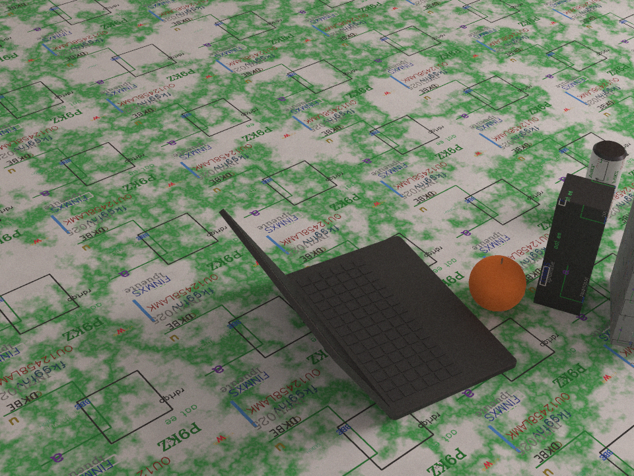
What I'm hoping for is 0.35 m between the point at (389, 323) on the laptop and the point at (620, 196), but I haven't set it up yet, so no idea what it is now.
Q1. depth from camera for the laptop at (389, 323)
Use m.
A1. 1.47 m

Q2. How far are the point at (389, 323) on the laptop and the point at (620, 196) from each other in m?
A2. 0.52 m

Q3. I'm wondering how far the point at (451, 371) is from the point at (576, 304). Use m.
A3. 0.23 m

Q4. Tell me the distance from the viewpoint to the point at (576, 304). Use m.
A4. 1.5 m

